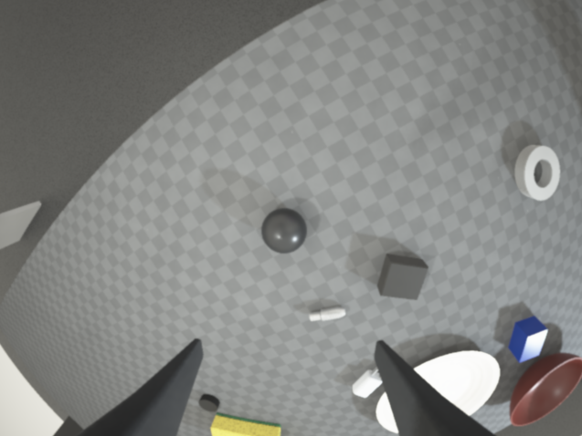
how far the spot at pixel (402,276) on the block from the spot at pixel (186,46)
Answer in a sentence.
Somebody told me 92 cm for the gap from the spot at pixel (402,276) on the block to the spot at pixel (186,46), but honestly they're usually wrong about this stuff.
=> Between the spot at pixel (402,276) on the block and the spot at pixel (186,46), the distance is 121.1 cm.
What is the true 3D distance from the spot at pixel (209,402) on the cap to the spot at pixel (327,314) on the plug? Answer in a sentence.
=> Measured in 3D, the distance from the spot at pixel (209,402) on the cap to the spot at pixel (327,314) on the plug is 25.3 cm.
